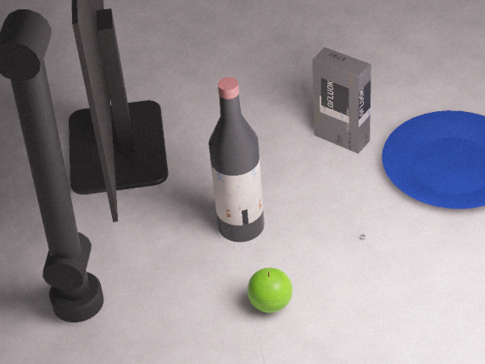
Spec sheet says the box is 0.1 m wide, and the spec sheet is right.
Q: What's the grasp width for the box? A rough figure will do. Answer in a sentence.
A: It's 0.1 m.
